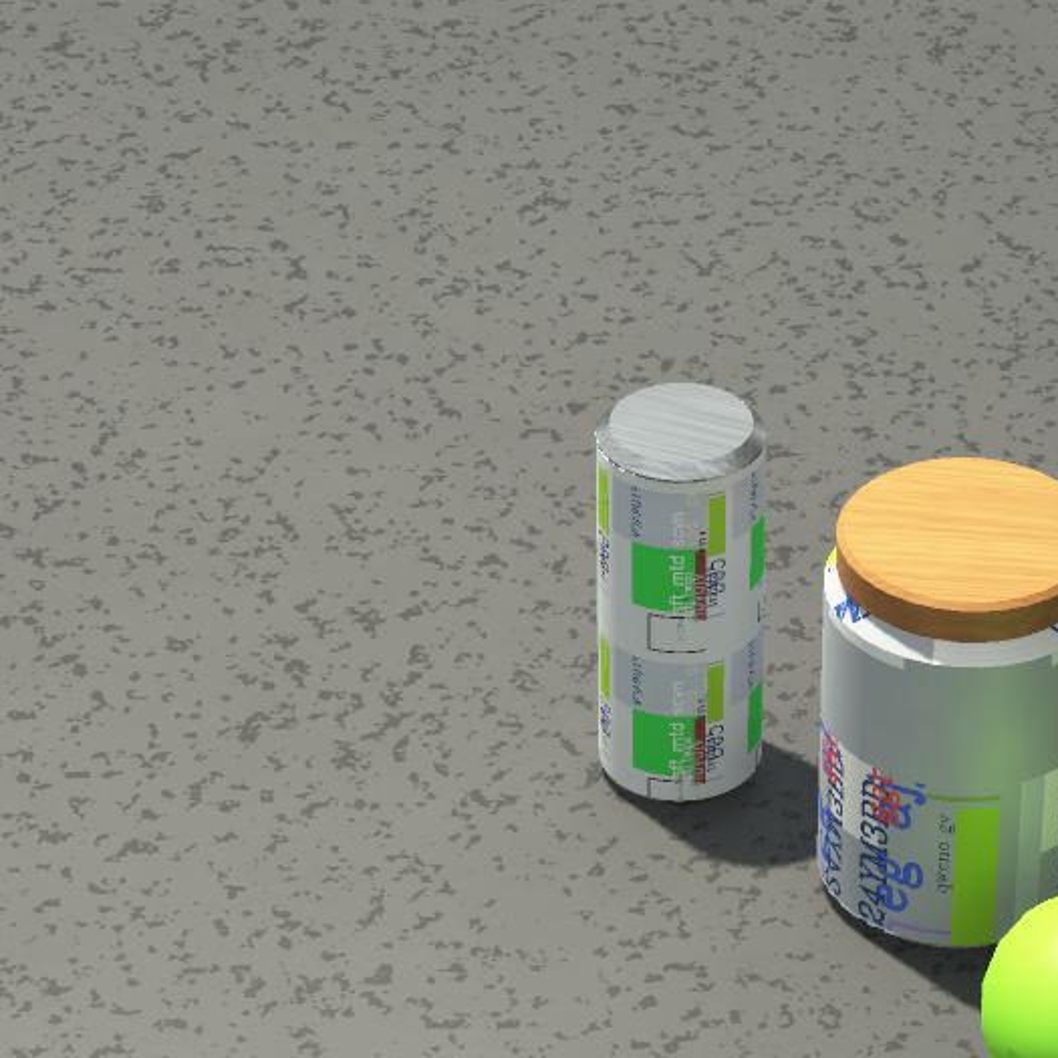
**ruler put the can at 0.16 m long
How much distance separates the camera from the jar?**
1.58 m

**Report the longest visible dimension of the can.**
0.16 m

